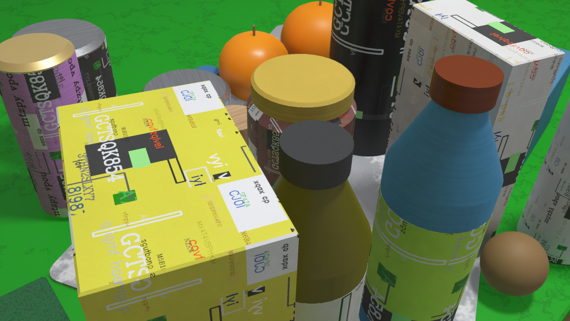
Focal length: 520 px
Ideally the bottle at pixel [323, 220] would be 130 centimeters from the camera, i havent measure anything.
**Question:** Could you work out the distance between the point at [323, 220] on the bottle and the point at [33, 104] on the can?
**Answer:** 22.9 centimeters.

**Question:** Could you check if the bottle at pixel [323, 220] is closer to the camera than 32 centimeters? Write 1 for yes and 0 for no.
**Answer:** 1

